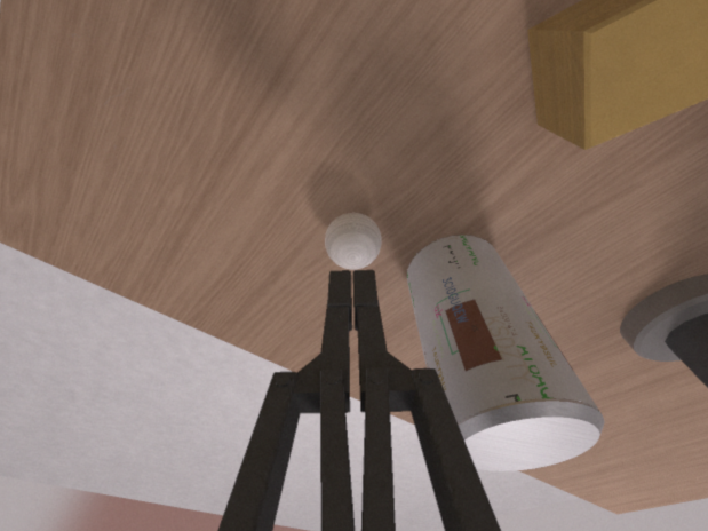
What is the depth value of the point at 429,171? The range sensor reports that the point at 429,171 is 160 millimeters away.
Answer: 160 millimeters
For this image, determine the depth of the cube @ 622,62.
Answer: 97 millimeters
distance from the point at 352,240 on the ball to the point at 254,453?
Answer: 103 millimeters
